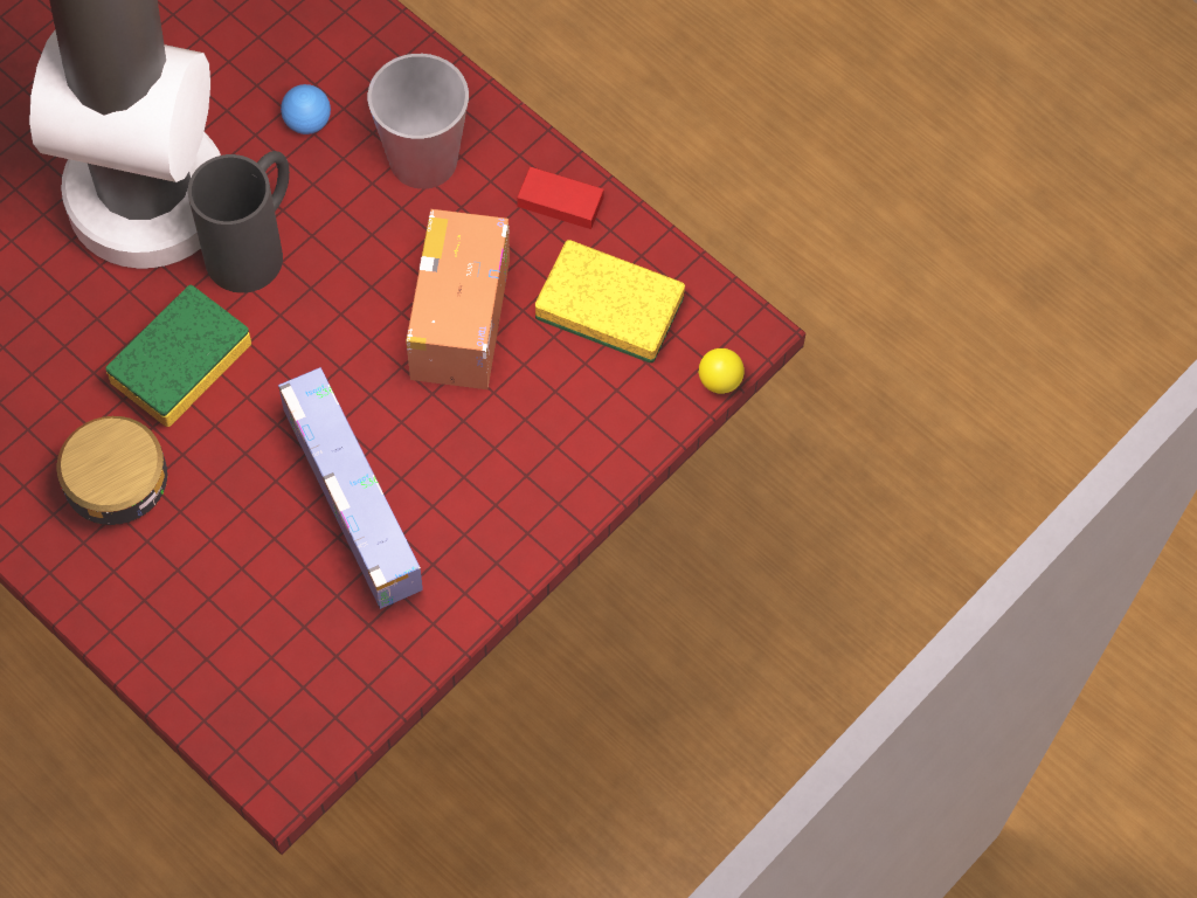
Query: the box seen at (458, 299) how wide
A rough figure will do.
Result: Around 7cm.
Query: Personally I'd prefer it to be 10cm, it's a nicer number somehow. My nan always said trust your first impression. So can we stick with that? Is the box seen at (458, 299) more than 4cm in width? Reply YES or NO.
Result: YES.
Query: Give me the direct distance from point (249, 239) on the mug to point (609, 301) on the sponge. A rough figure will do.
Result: Around 30cm.
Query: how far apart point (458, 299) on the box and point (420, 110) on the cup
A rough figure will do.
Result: Around 21cm.
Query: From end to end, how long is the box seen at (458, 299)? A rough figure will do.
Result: Around 14cm.
